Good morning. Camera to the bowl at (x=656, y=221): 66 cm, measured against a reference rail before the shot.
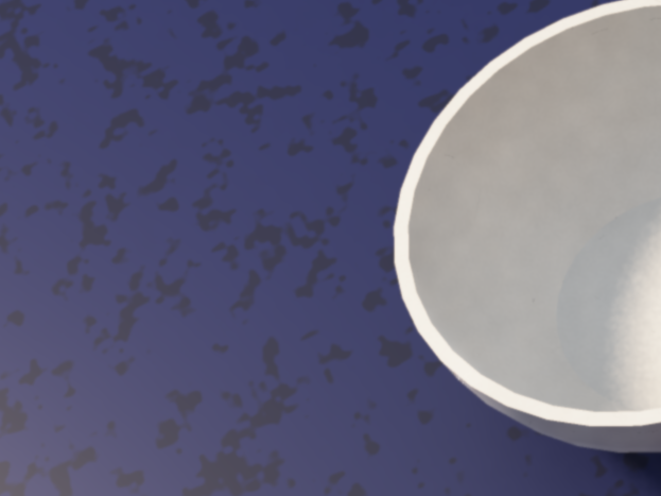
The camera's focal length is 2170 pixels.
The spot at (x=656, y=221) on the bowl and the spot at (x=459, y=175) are 6.4 cm apart.
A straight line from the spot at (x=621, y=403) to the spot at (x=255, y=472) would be 11.6 cm long.
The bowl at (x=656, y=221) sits 66 cm from the camera.
